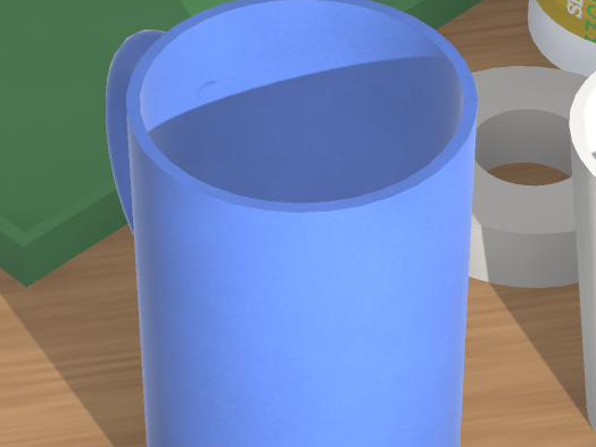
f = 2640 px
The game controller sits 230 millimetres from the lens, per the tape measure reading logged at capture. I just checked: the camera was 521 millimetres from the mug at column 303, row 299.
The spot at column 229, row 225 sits 512 millimetres from the camera.
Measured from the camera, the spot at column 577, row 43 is 698 millimetres away.
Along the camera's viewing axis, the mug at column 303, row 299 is 521 millimetres out.
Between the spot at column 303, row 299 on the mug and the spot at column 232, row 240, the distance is 19 millimetres.
